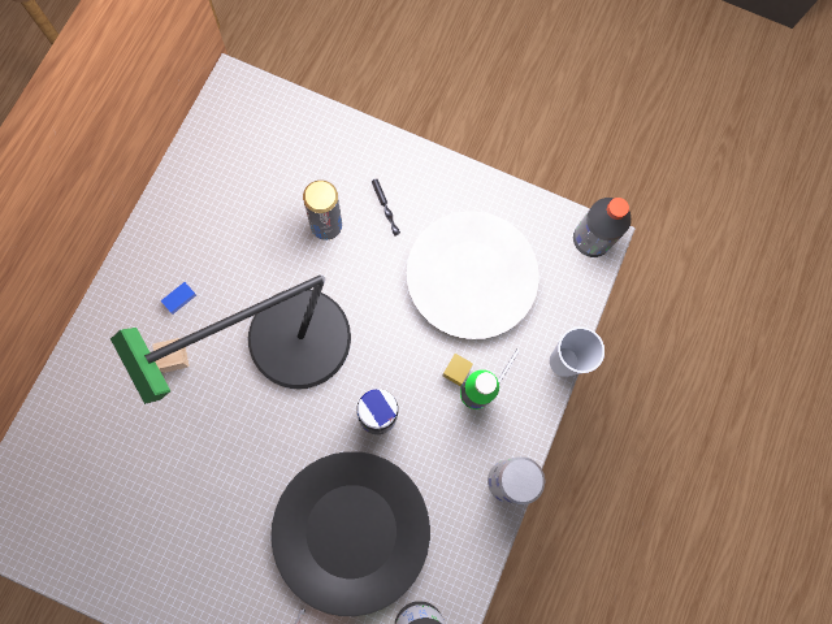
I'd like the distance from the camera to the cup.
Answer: 47.5 inches
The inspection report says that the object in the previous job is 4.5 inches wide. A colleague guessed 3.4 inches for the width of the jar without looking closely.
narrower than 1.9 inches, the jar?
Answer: Nope
